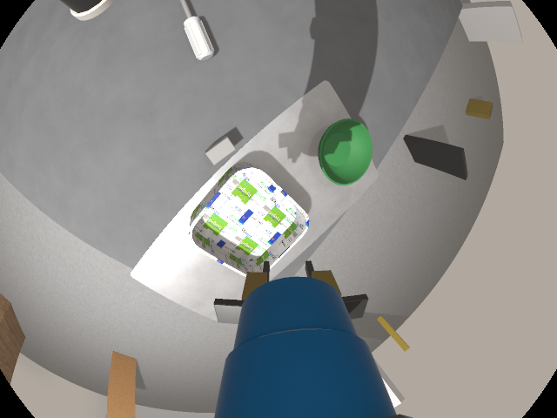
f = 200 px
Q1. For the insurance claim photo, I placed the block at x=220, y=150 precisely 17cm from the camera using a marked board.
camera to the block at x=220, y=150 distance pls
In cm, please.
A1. The camera is 17cm from the block at x=220, y=150.

